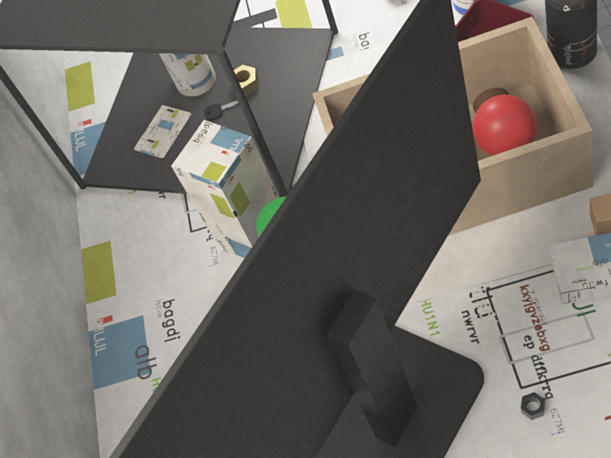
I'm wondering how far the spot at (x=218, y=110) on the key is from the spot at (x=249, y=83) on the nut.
2.4 inches
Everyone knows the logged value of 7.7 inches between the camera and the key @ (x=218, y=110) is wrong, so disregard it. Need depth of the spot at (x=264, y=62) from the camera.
62.1 inches
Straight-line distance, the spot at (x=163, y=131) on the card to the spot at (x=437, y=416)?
24.1 inches
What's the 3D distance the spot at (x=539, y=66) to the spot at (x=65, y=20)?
23.6 inches
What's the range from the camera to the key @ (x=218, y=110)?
60.7 inches
